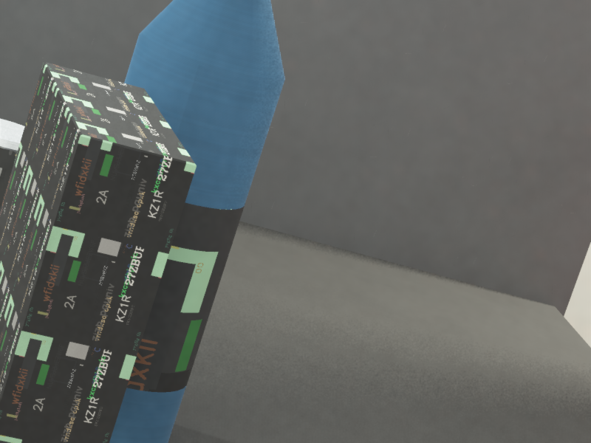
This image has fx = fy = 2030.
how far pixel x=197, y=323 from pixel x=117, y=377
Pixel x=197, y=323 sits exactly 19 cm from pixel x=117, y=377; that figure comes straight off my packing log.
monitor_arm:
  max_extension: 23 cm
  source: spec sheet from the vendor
19 cm
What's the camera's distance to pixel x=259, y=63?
115.2 cm
